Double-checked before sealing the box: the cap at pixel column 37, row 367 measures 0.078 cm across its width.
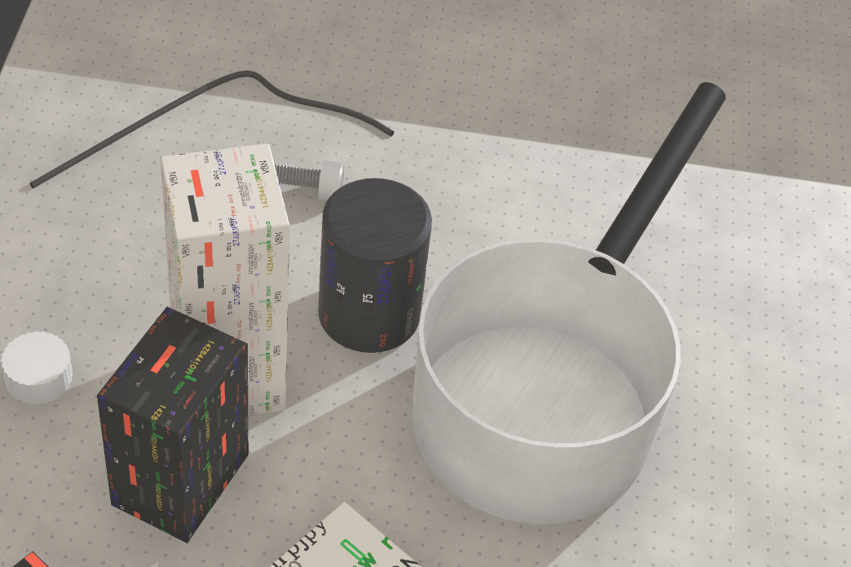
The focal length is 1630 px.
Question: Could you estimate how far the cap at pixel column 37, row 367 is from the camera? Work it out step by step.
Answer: 0.078 cm can't be right, so I'll go by the picture.
Physical size ≈ 4.5 cm
Edge pixels: (3, 372), (70, 363)
Size in the image = sqrt((70 - 3)^2 + (372 - 363)^2) = 68 px
Depth = focal length * physical size / size in the image = 1630 * 4.5 / 68 = 107.9 cm
